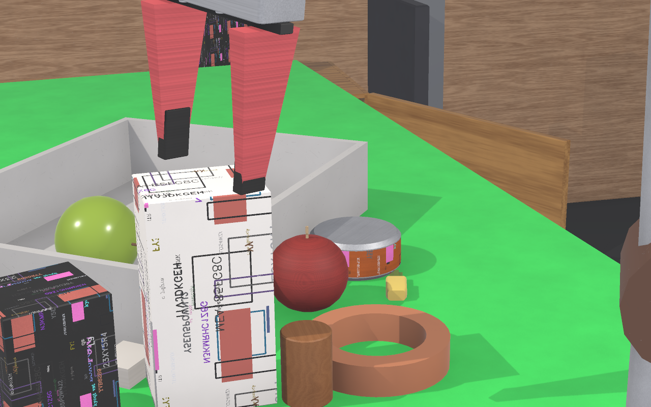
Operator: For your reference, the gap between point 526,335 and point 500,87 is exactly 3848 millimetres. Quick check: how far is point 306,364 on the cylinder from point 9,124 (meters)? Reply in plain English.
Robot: I get 1.183 m.
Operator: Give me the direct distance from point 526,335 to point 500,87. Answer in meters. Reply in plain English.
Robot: That's given as 3.848 m.
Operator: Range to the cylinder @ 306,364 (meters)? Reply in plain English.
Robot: 1 m.
